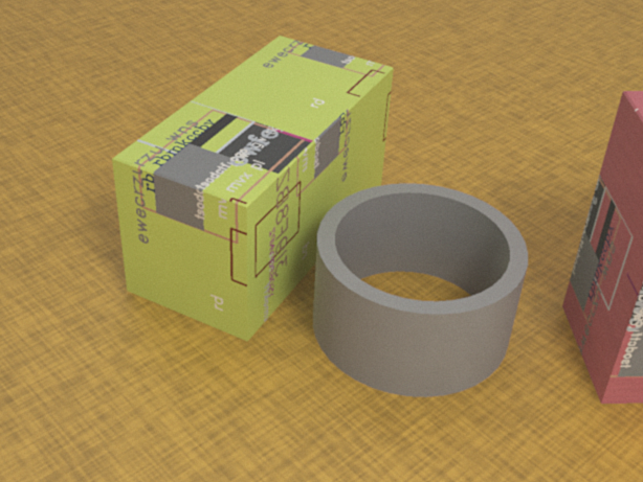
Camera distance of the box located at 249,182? Approximately 377 mm
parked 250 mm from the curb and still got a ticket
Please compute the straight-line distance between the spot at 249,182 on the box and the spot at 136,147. Approximately 55 mm
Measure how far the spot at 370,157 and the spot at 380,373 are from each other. Approximately 136 mm
